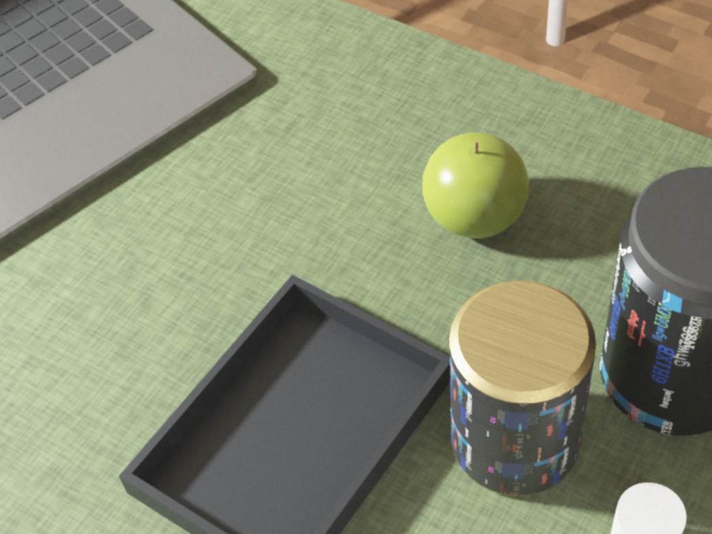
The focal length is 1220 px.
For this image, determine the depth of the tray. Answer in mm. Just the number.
713

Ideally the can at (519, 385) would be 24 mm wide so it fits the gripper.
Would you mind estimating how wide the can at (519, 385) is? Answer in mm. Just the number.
71

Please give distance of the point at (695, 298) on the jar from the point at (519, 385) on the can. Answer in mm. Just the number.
96

